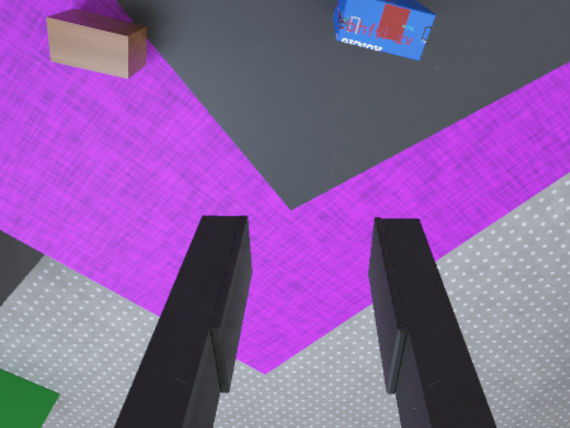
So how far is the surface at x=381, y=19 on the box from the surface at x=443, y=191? roughly 23.8 cm
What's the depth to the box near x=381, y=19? roughly 25.7 cm
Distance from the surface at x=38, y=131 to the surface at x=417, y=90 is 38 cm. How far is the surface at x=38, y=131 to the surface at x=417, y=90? 38 cm
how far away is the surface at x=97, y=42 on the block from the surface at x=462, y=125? roughly 33.7 cm
